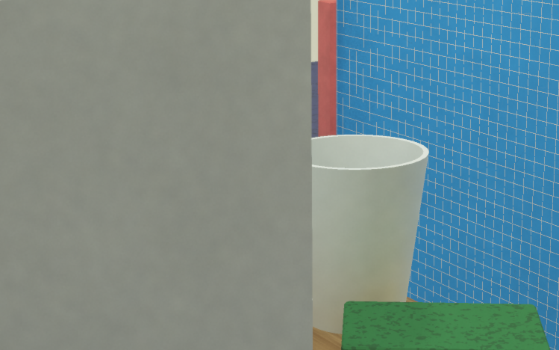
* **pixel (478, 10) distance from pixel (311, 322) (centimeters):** 76.1
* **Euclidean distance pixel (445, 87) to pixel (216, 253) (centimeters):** 83.1
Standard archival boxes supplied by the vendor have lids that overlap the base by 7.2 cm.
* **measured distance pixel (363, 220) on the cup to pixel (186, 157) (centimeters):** 22.6
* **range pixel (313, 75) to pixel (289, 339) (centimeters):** 526.6
